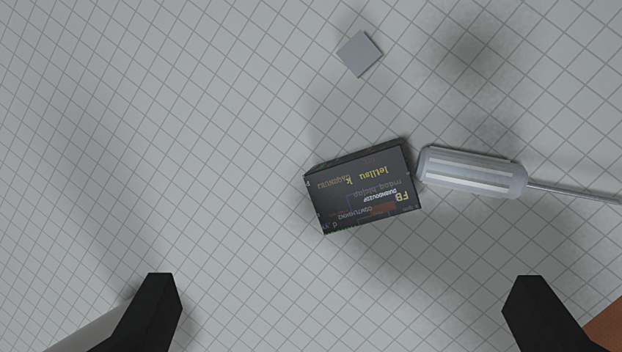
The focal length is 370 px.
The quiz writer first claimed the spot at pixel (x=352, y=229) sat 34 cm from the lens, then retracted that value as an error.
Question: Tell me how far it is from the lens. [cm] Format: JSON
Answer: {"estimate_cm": 26.3}

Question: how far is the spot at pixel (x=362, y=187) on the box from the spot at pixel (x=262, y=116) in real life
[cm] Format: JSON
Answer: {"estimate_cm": 9.1}

